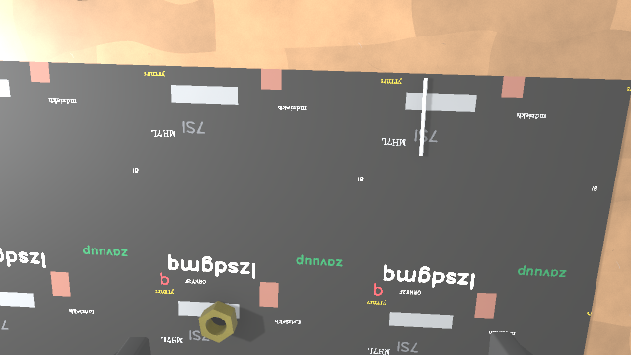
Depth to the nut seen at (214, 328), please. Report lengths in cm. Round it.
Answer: 40 centimeters
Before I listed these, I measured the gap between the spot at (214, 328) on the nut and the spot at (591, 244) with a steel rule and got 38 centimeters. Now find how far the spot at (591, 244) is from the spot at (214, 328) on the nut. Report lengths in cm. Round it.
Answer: 38 centimeters
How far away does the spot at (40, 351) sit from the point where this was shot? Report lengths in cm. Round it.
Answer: 43 centimeters
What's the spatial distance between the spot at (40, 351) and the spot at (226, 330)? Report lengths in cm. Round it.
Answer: 21 centimeters
